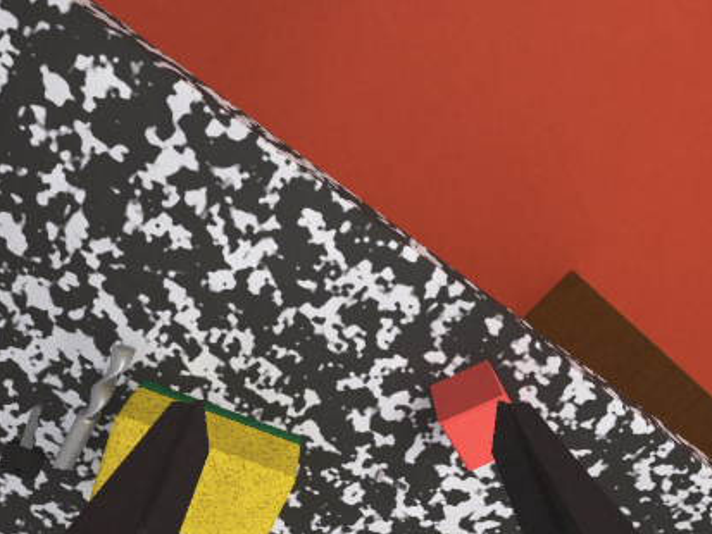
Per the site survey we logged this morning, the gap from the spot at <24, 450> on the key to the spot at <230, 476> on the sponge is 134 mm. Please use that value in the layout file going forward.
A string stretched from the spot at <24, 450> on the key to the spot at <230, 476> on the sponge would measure 134 mm.
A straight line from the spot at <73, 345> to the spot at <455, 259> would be 902 mm long.
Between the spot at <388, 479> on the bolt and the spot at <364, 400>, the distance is 53 mm.
